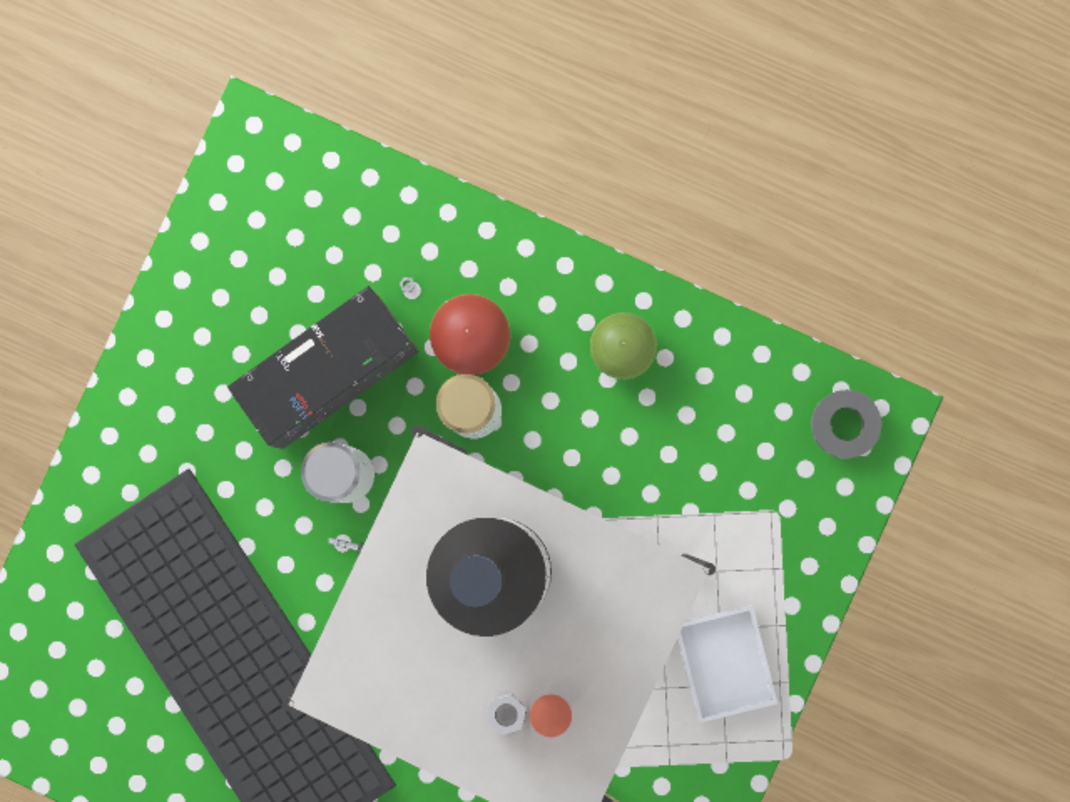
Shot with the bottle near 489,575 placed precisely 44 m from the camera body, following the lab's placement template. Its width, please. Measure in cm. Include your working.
44 m can't be right, so I'll go by the picture.
Distance ≈ 146.0 cm
Edges: (427, 577), (550, 577)
Size in the image = 550 - 427 = 123 px
Focal length ≈ 2300 px
Physical size = distance · size in the image / focal length = 146.0 · 123 / 2300 = 7.8 cm
